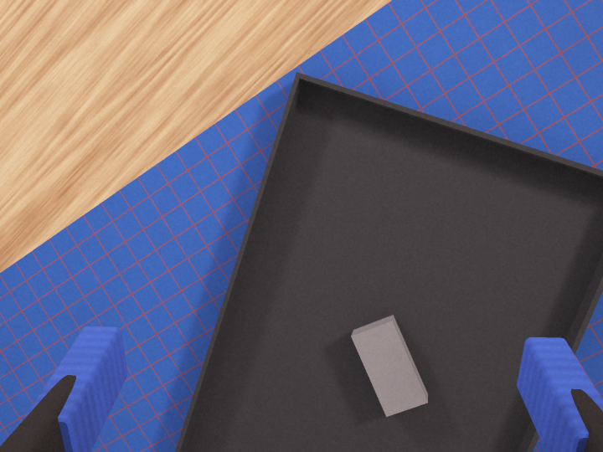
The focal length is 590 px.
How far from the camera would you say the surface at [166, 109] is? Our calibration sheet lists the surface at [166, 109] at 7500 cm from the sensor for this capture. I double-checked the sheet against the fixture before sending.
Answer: I think there's been a mix-up: it looks like 36.8 cm, not 7500 cm.
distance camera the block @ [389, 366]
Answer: Somewhere near 34 cm.
